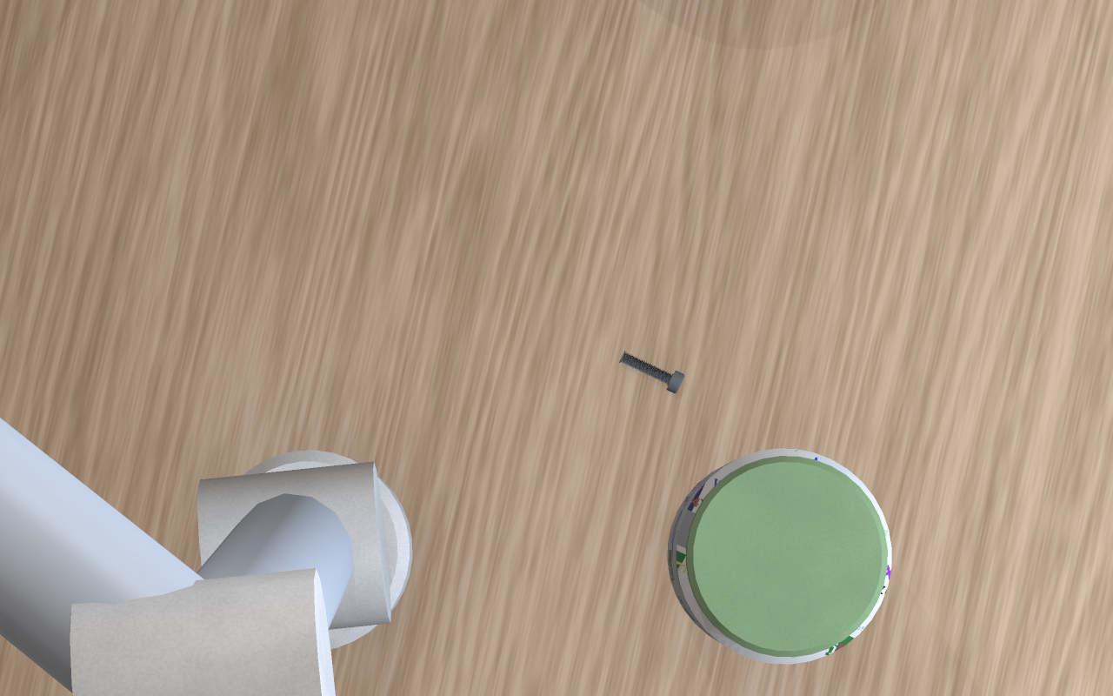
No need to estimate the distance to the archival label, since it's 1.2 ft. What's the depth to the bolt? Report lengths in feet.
4.7 ft
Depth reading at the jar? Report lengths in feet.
4.2 ft
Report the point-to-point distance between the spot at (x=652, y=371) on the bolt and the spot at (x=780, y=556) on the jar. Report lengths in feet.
0.5 ft
